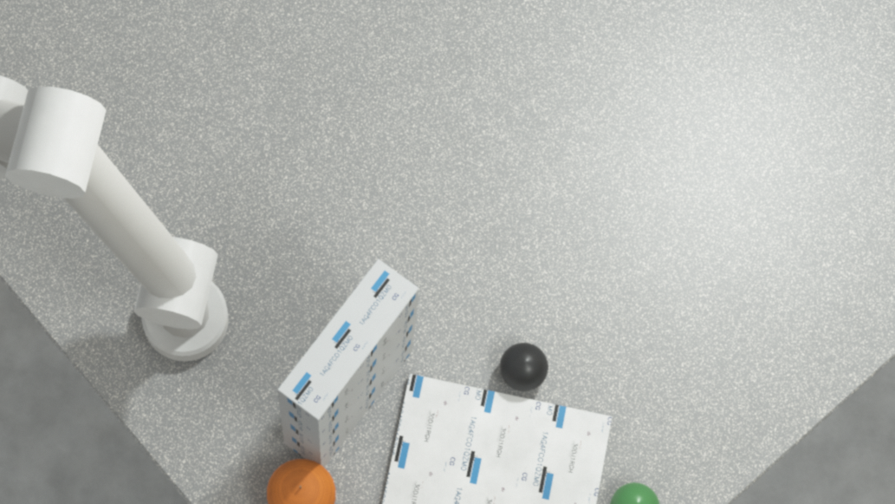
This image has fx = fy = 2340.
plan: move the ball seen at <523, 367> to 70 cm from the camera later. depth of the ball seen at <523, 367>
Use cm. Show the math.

True size ≈ 5.6 cm
Opposite edges: (499, 367), (548, 367)
Size in pixels = 548 − 499 = 49 px
Distance from the camera = focal length × true size ÷ size in pixels = 2340 × 5.6 ÷ 49 = 267.4 cm
